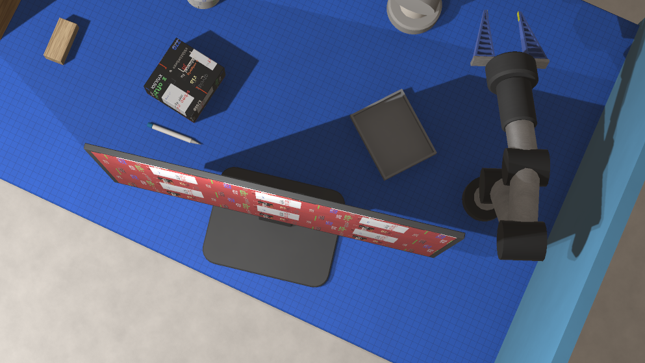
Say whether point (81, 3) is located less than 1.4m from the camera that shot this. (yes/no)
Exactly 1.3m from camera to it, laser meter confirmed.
Yes.
